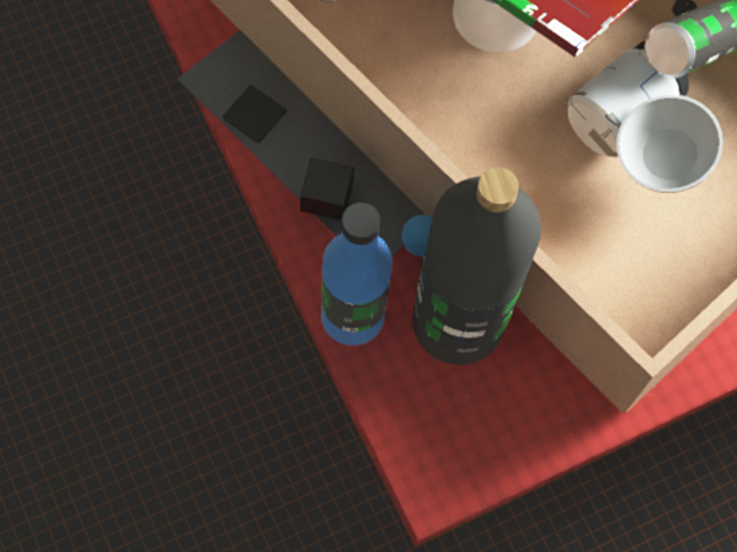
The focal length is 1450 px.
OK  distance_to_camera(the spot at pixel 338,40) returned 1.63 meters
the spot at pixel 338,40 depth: 1.63 meters
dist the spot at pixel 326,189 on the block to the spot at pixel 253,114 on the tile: 0.14 meters
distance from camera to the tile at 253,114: 1.59 meters
